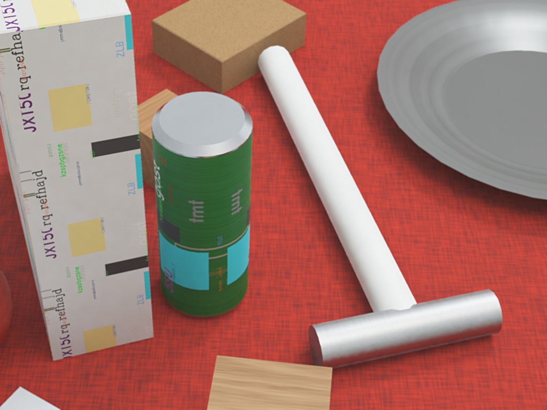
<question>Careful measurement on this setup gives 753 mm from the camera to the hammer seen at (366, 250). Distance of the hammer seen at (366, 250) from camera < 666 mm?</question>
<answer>No</answer>
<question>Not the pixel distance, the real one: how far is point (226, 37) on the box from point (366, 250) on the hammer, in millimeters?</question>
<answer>284 mm</answer>
